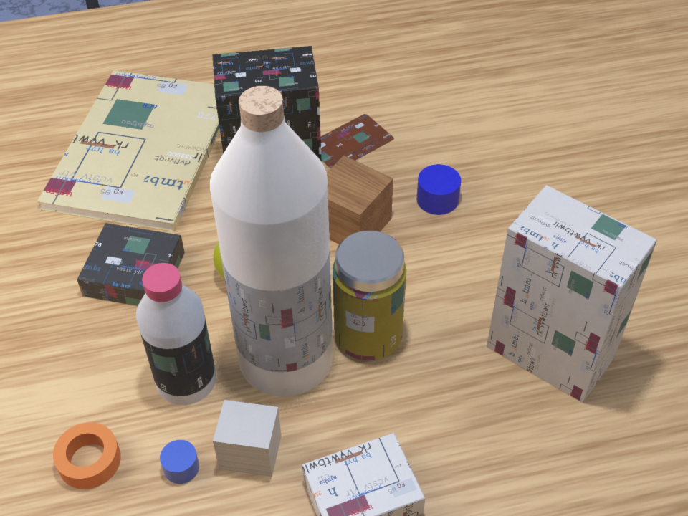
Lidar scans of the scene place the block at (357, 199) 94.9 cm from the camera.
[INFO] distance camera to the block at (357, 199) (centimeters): 94.9
